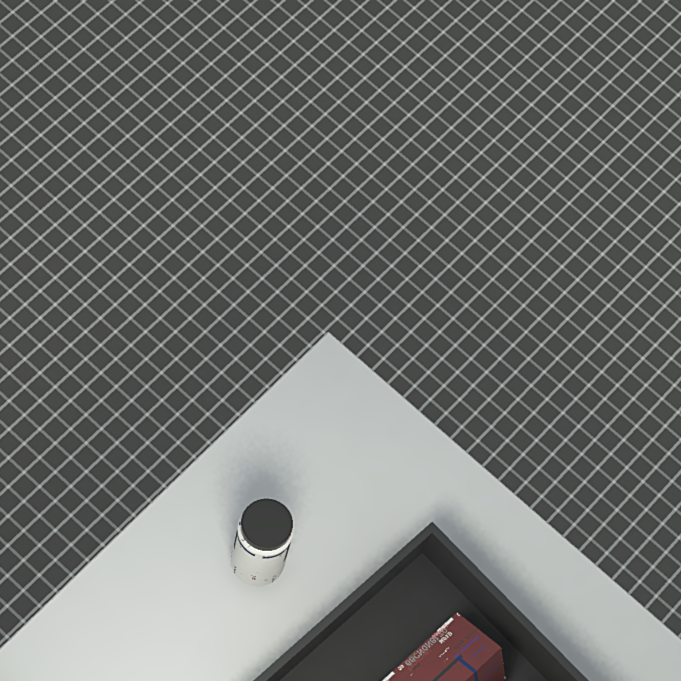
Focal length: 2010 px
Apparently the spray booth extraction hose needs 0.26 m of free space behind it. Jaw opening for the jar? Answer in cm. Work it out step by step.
Depth ~ 219.9 cm
Edges: (235, 535), (288, 548)
Span in the image = sqrt((288 - 235)**2 + (548 - 535)**2) = 55 px
Physical span = depth * span in the image / focal length = 219.9 * 55 / 2010 = 6.0 cm
